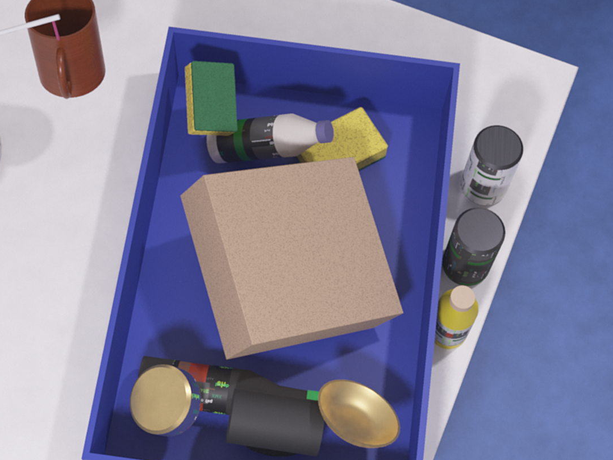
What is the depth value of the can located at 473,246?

1.57m.

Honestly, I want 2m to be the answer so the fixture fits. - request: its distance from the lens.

1.57m.

